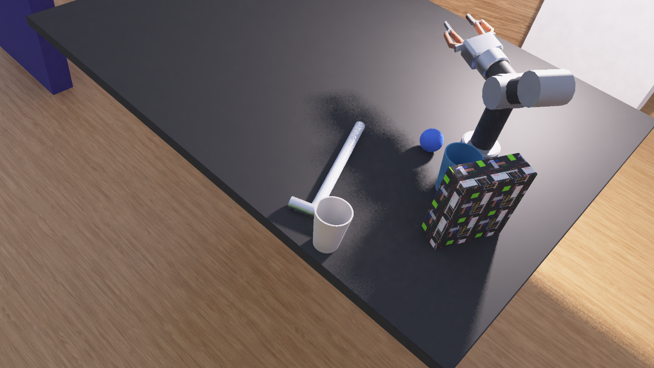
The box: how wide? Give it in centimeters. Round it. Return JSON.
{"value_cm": 20}

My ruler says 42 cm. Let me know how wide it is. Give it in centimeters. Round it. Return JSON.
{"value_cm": 42}

